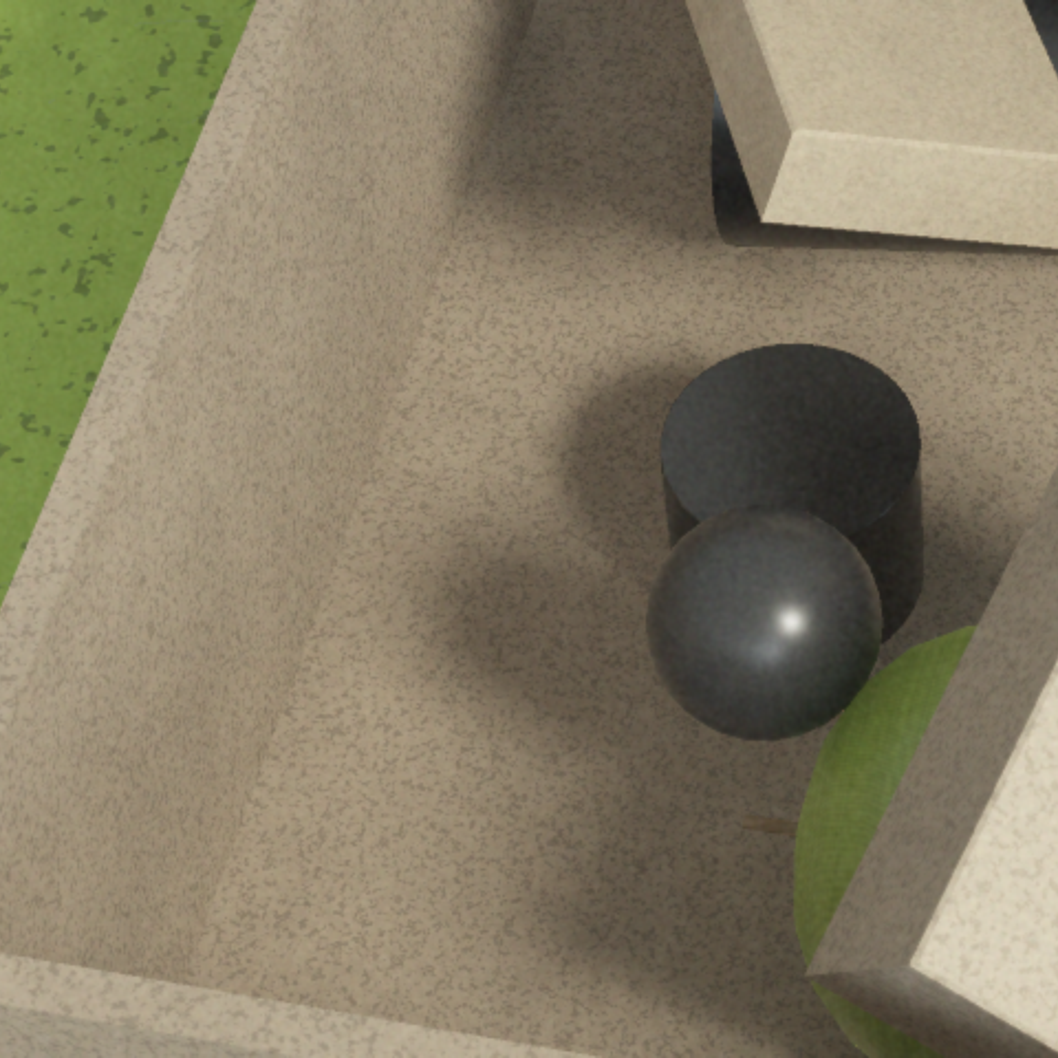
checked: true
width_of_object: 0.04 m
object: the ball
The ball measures 0.04 m across.
